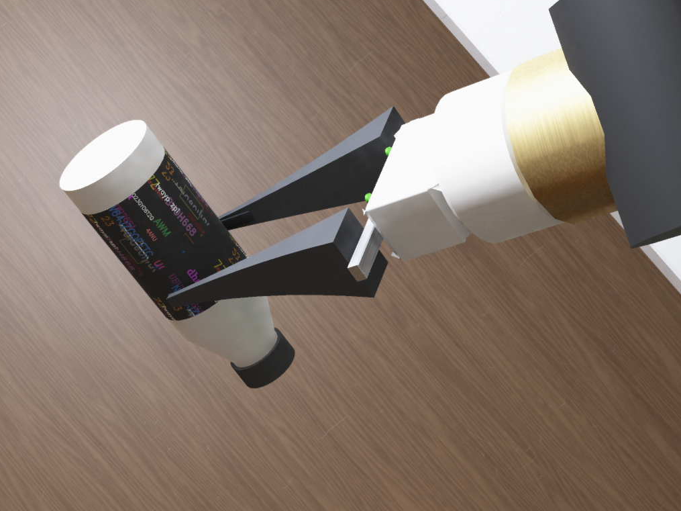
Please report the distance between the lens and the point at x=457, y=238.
approximately 806 mm

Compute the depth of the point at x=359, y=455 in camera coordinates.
approximately 1814 mm

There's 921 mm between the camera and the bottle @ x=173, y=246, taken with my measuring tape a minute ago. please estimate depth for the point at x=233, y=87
approximately 1942 mm

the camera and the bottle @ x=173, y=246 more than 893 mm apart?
yes

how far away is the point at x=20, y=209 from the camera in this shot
approximately 1922 mm

